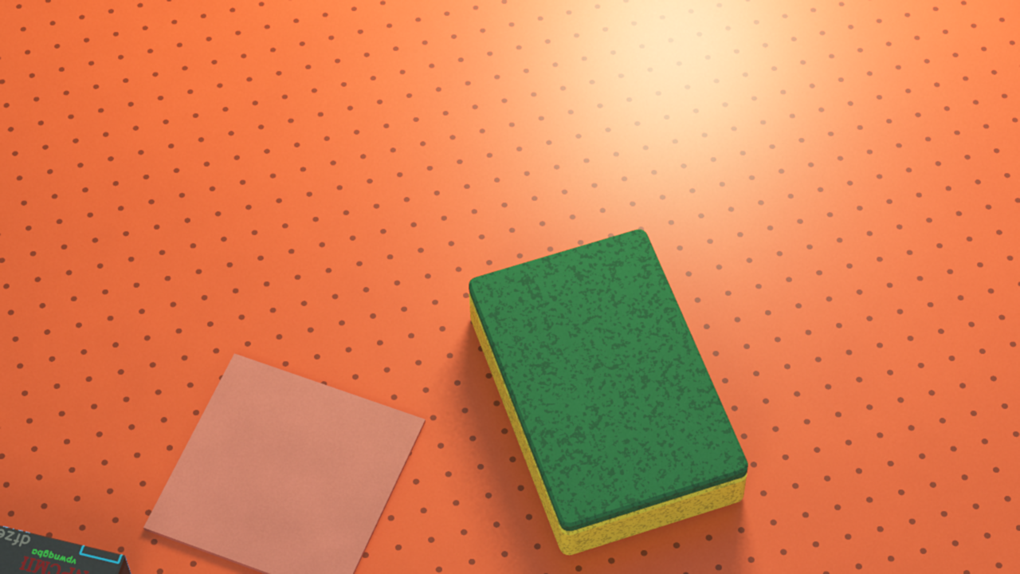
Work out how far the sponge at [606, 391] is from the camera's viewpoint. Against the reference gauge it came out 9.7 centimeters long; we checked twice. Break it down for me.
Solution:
Actual size ≈ 9.7 cm (your figure)
Endpoints: (555, 253), (661, 525)
Apparent size = √((661 - 555)² + (525 - 253)²) = 292 px
Focal length ≈ 2510 px
Depth = focal length · actual size / apparent size = 2510 · 9.7 / 292 = 83.4 cm
